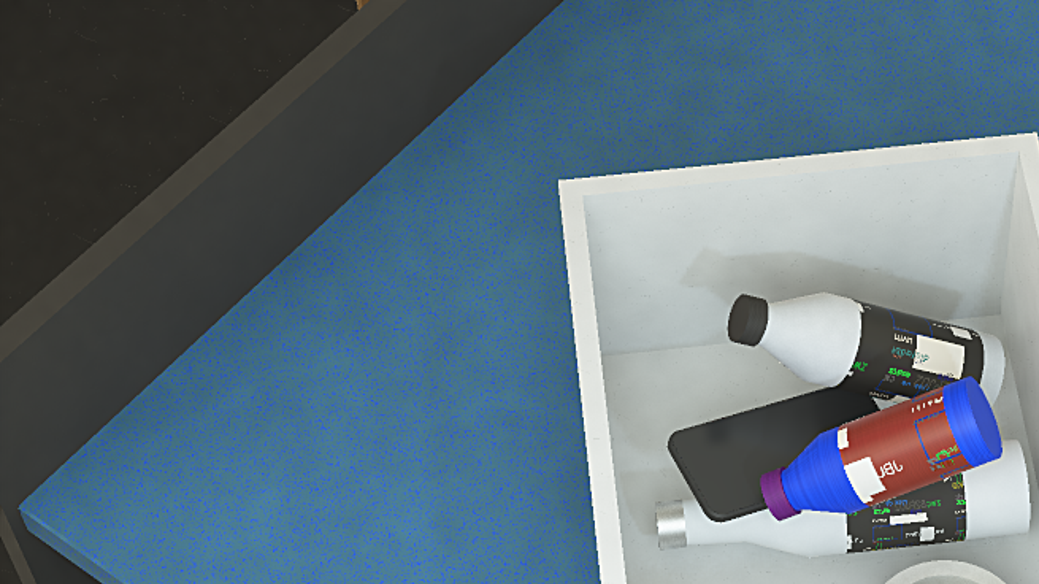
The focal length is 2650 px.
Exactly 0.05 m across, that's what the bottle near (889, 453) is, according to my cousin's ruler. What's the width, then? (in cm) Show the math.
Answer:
Actual span ~ 5.0 cm, as given
So the width is 5.0 cm.
